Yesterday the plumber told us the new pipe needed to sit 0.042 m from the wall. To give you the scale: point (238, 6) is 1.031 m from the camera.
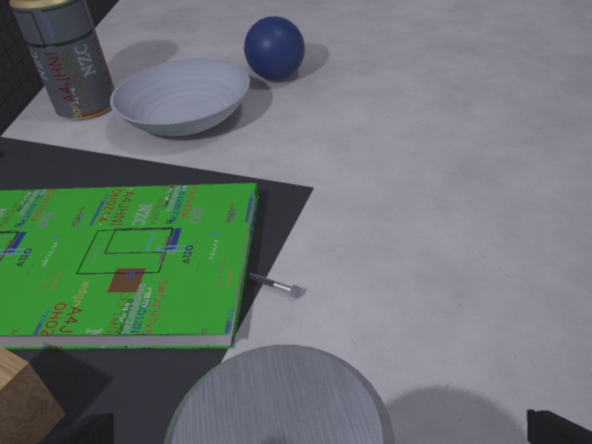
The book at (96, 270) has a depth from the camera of 0.476 m.
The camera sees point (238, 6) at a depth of 1.031 m.
